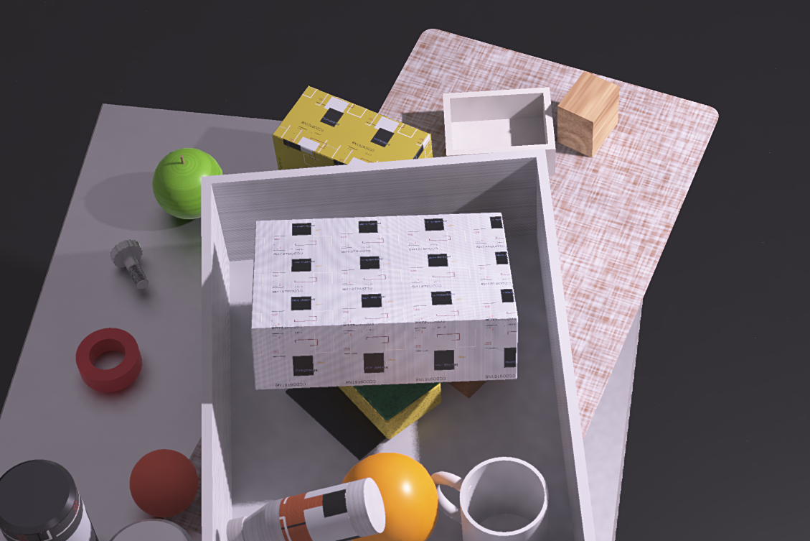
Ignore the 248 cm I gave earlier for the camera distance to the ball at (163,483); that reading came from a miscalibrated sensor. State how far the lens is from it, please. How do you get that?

Real size ≈ 5.5 cm
Edges: (139, 507), (187, 459)
Size in pixels = √((187 - 139)² + (507 - 459)²) = 68 px
Focal length ≈ 1950 px
Depth = focal length × real size / size in pixels = 1950 × 5.5 / 68 = 157.7 cm
